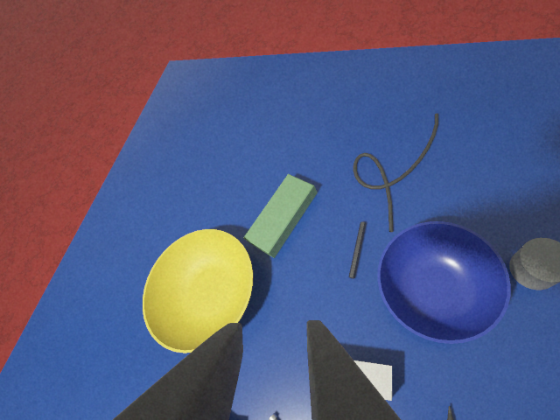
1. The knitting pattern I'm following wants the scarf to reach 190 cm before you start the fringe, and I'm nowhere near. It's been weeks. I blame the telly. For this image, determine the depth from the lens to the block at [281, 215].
Approx. 45.6 cm
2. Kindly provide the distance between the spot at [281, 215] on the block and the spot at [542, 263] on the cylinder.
Approx. 30.9 cm
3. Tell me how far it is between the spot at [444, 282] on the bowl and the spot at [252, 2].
Approx. 235.3 cm
